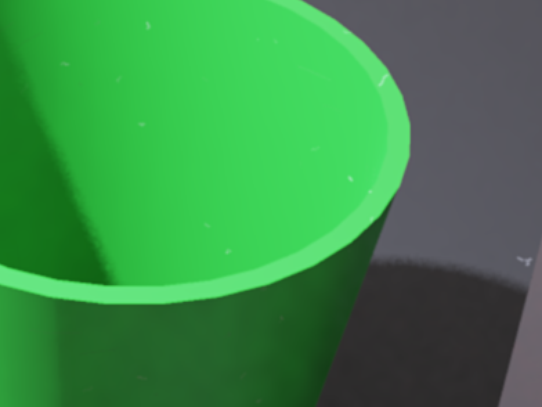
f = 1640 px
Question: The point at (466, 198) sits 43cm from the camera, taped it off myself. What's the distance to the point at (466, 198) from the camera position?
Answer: 43cm

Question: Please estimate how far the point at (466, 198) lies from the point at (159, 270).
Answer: 11.1cm

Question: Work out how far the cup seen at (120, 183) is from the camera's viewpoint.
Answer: 33.8cm

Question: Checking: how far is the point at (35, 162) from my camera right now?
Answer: 33cm

